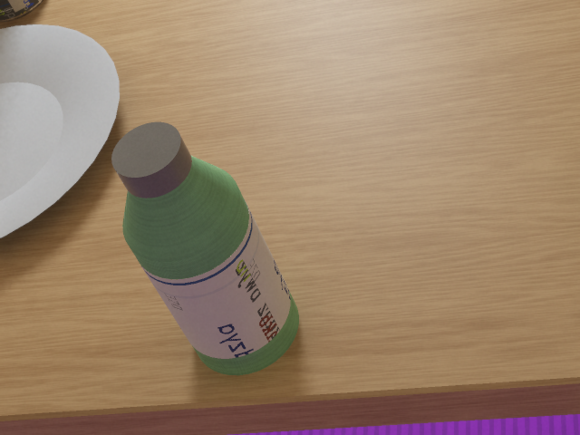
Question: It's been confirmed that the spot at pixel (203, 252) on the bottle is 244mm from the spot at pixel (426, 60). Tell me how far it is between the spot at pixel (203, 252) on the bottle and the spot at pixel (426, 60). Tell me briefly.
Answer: Straight line: 244mm.

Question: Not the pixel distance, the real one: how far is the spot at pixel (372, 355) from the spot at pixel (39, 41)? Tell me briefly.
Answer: 363mm

